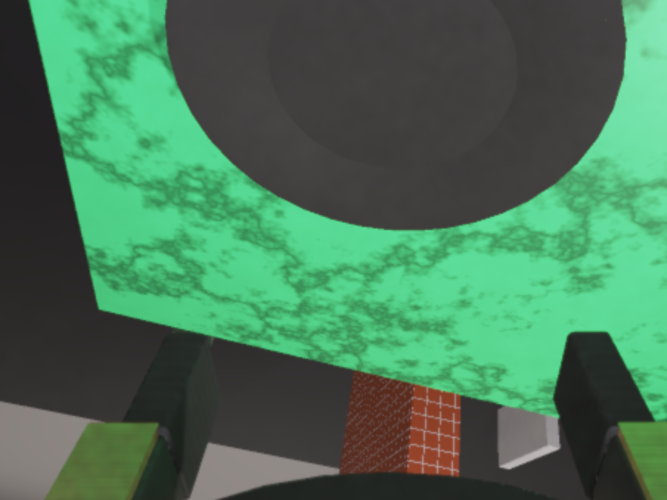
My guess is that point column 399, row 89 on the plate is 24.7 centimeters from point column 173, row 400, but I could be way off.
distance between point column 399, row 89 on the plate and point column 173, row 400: 27.6 centimeters
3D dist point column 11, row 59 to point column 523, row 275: 152 centimeters
